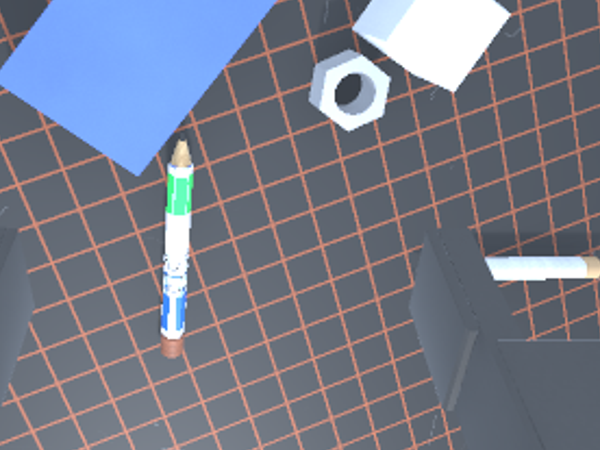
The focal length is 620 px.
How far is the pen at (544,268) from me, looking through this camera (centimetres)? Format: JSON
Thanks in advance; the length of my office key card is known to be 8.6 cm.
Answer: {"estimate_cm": 30}
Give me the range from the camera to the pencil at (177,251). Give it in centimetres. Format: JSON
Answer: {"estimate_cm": 24.4}
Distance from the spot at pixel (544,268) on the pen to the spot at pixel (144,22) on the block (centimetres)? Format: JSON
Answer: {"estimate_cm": 21.1}
